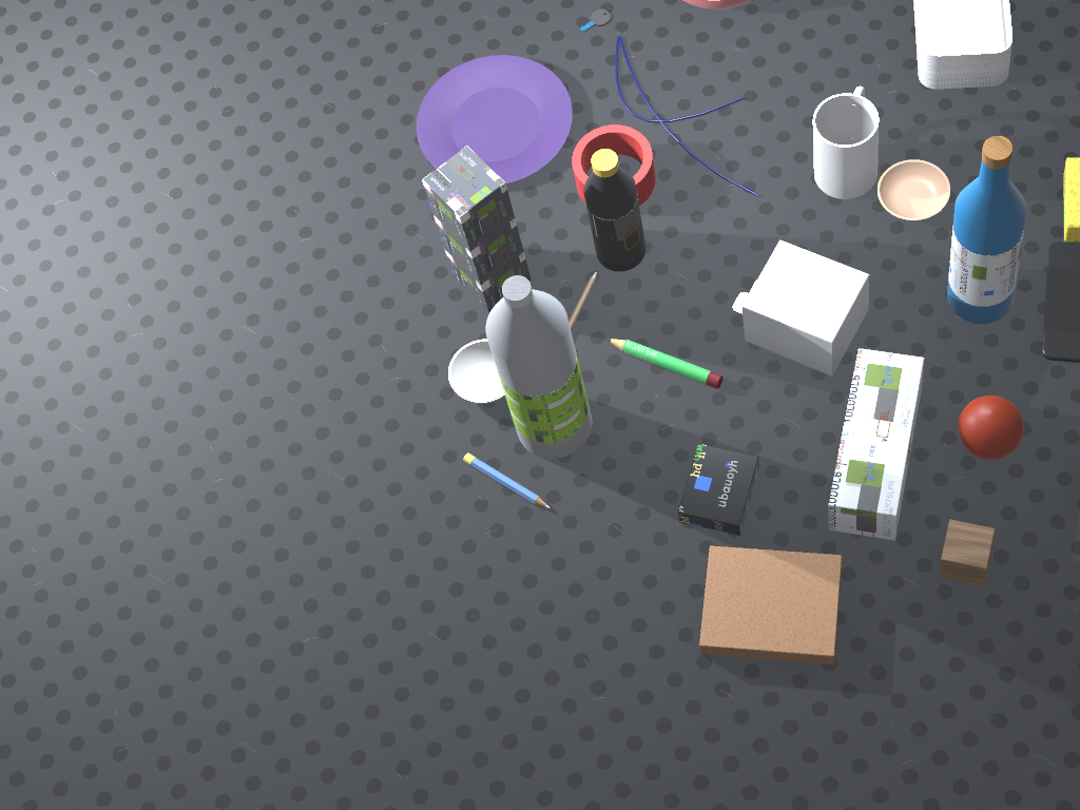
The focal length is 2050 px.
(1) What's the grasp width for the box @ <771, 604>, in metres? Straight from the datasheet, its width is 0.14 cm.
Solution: About 0.14 metres, going by the photo. Is 0.14 cm a typo?
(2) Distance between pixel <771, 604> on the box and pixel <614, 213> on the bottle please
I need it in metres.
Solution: 0.48 metres
